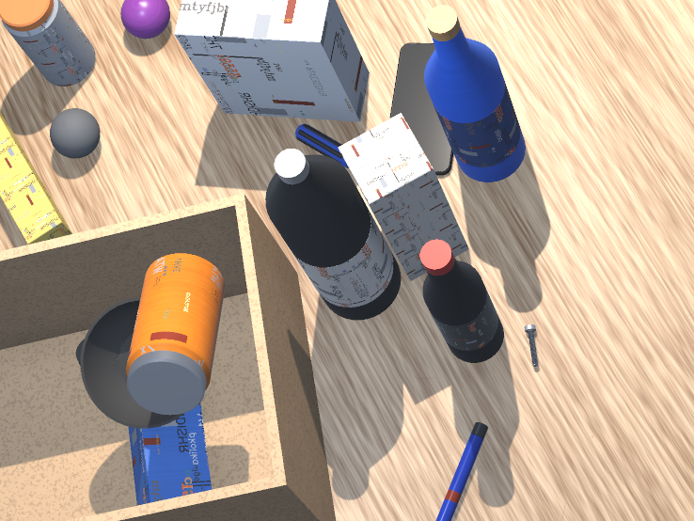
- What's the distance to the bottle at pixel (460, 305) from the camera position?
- 1.97m
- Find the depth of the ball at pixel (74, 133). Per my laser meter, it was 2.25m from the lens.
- 2.25m
